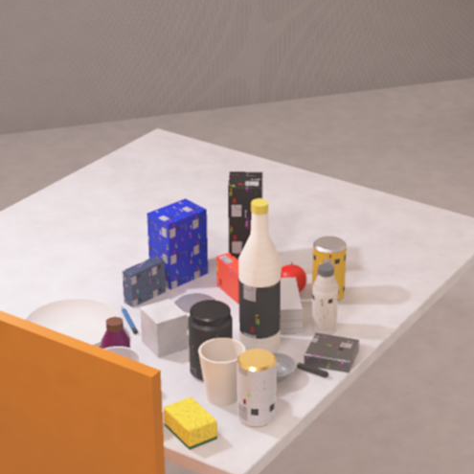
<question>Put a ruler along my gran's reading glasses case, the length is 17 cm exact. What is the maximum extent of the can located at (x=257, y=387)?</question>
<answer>13 cm.</answer>
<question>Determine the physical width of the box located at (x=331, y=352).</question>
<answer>9 cm.</answer>
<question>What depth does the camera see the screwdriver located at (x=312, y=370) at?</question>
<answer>232 cm.</answer>
